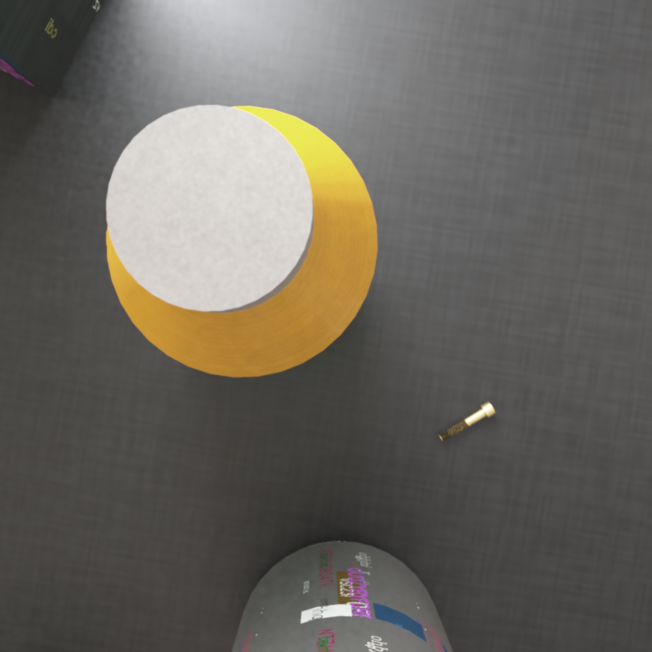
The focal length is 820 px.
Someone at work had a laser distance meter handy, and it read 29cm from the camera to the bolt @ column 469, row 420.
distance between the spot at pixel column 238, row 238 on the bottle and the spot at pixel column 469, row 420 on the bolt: 17.9cm
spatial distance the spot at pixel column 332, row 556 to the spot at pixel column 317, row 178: 15.1cm
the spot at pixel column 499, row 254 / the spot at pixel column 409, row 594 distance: 12.1cm
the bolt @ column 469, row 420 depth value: 29cm
